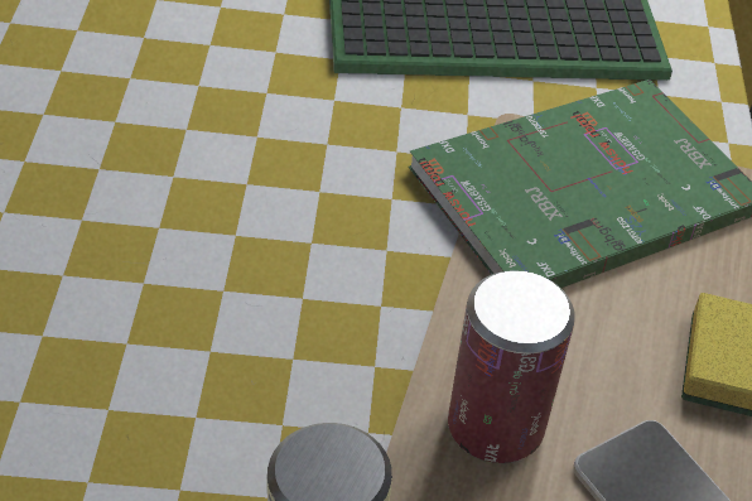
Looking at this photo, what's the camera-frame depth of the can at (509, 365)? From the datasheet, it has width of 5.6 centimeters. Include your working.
Actual size = 5.6 cm (as stated)
Edges: (458, 358), (559, 375)
Apparent size = sqrt((559 - 458)^2 + (375 - 358)^2) = 102 px
Focal length ≈ 1250 px
Distance from the camera = focal length * actual size / apparent size = 1250 * 5.6 / 102 = 68.6 cm
